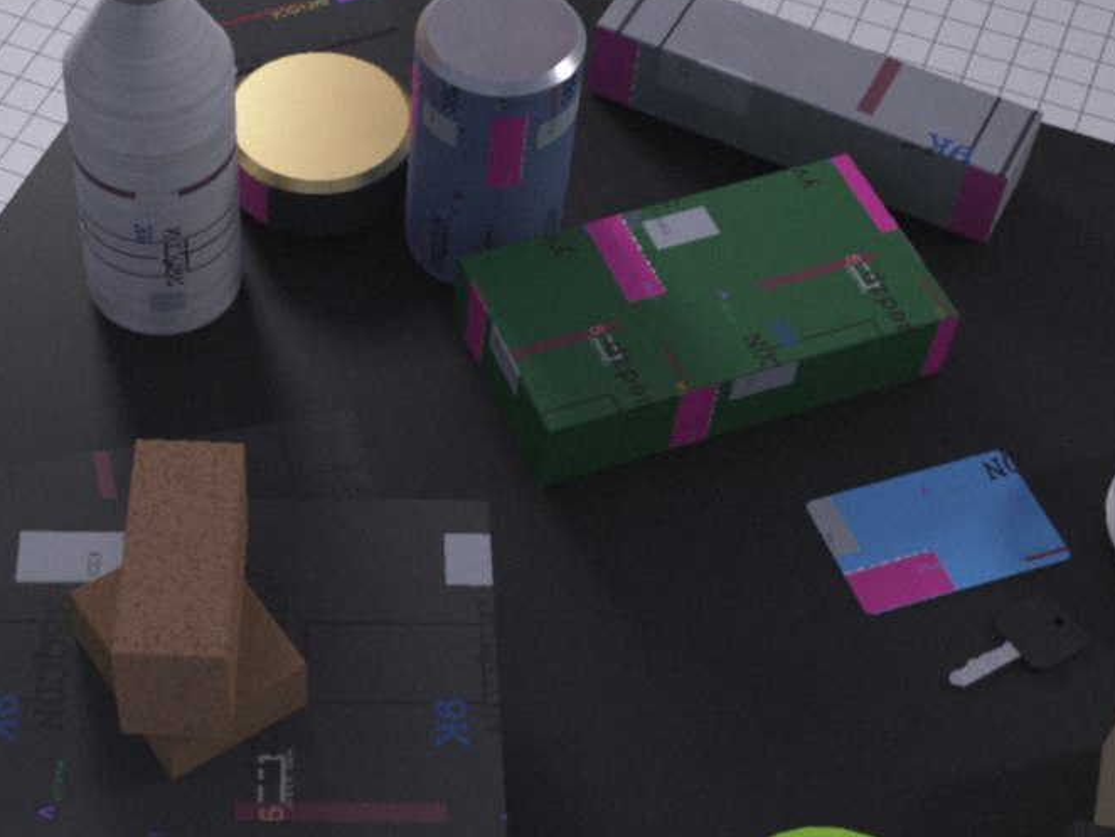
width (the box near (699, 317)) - 10cm.
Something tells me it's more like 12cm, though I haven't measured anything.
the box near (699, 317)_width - 10cm.
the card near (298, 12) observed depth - 103.3cm.
